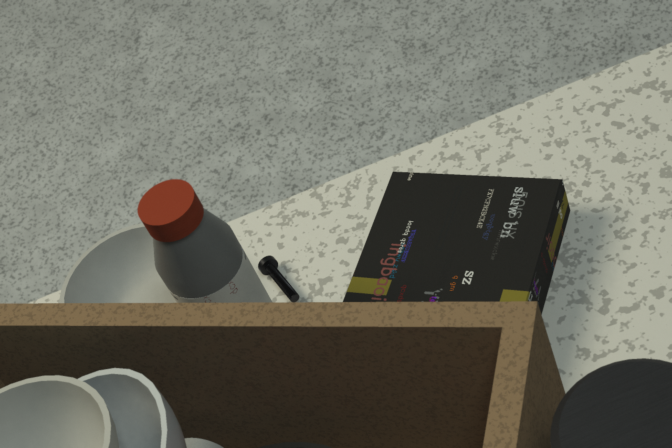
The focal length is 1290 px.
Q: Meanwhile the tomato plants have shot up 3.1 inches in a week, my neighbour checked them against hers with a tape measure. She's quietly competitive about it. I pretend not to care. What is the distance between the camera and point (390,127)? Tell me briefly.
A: Estimated at 76.7 inches.
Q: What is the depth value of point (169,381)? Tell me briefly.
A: 24.7 inches, roughly.
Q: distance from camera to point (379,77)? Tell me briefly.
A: The camera is 79.9 inches from point (379,77).
